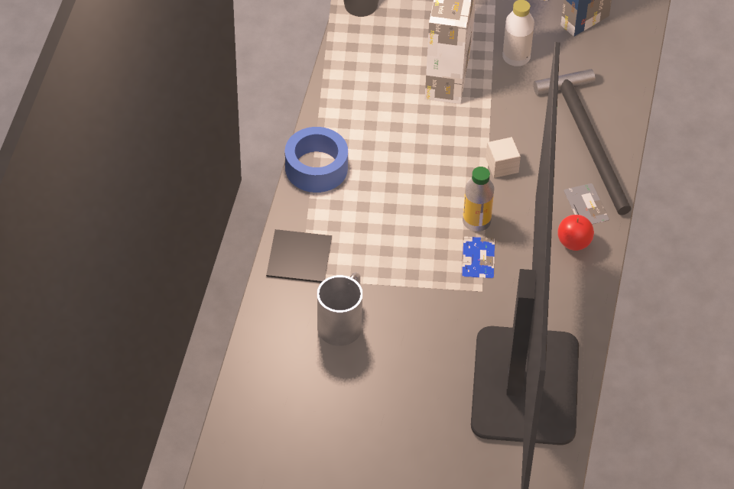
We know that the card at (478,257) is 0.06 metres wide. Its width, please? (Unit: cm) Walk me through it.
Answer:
True size ≈ 6.0 cm (as stated)
So the width is 6.0 cm.
